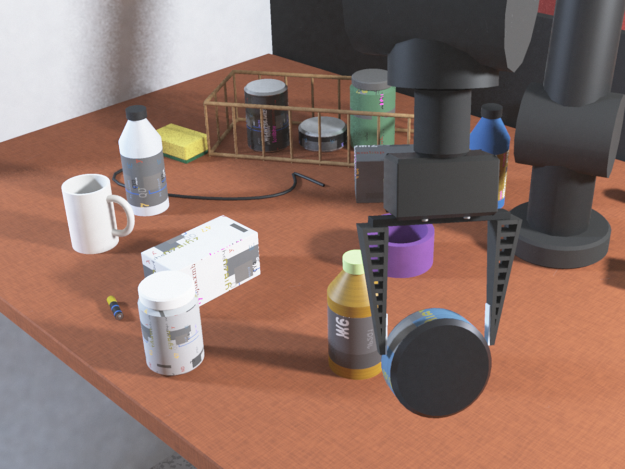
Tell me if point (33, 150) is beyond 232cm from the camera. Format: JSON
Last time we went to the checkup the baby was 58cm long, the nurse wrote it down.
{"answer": false}
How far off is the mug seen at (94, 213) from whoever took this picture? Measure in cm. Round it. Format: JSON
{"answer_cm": 121}
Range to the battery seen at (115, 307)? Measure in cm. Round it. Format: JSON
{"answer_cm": 111}
